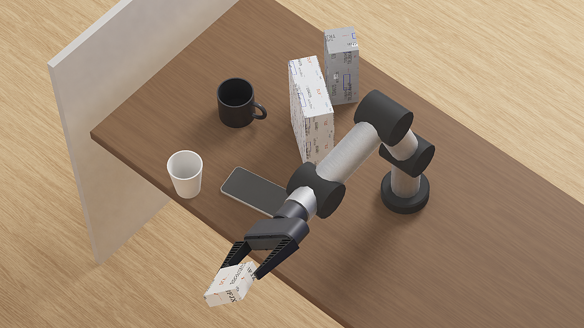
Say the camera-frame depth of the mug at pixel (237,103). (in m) About 3.87m.
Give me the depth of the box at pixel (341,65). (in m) 3.75m from the camera.
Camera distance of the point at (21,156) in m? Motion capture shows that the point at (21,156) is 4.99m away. According to the information above, 4.99m.
